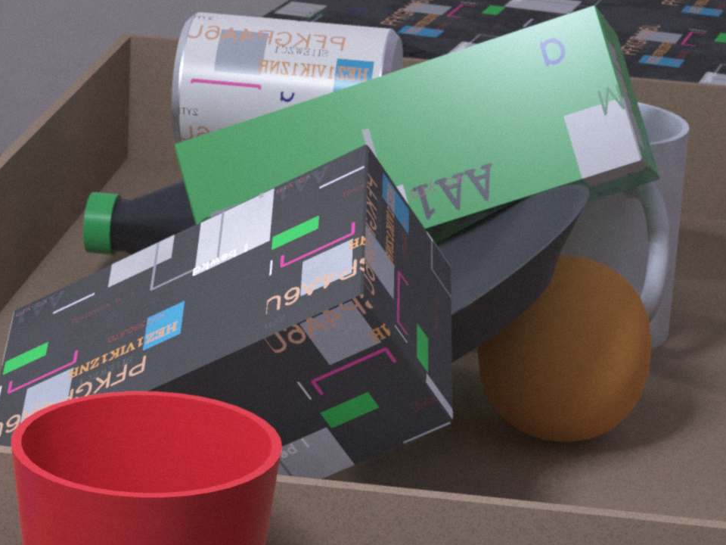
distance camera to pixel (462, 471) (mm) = 1035
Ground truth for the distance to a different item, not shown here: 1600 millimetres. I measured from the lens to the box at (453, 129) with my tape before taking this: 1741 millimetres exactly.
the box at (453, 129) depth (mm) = 1741
